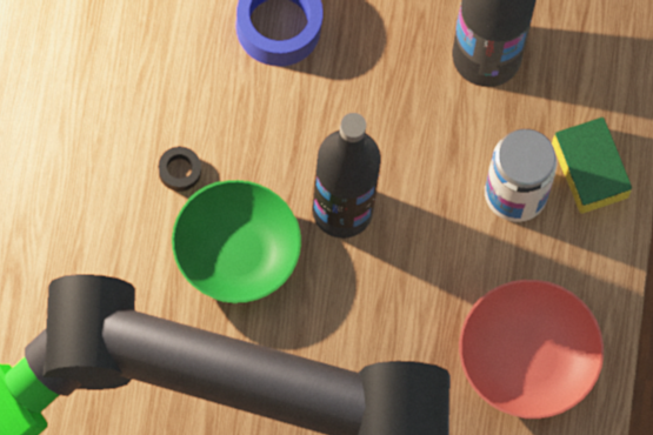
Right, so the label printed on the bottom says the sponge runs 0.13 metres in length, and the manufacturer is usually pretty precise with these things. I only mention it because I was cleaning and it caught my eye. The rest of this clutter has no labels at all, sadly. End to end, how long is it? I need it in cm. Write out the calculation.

Real size ~ 13.0 cm (as stated)
Answer: 13.0 cm
